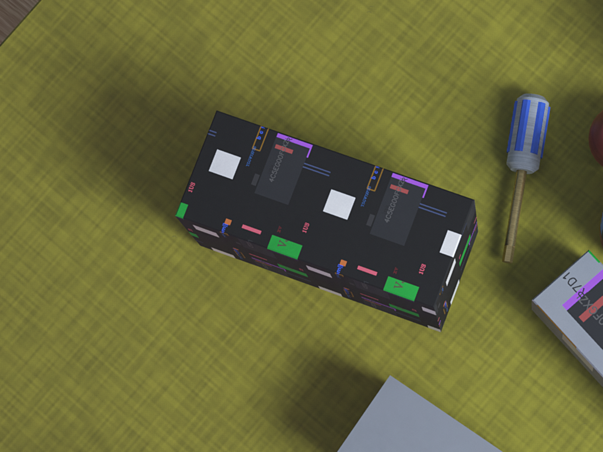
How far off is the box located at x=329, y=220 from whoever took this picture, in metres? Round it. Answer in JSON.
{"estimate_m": 1.15}
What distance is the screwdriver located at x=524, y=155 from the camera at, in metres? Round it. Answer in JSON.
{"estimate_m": 1.22}
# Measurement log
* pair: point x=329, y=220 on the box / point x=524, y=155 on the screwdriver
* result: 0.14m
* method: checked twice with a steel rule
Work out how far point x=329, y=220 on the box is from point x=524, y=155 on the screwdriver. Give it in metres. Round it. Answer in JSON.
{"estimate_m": 0.14}
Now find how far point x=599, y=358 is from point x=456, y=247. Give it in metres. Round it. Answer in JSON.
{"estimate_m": 0.11}
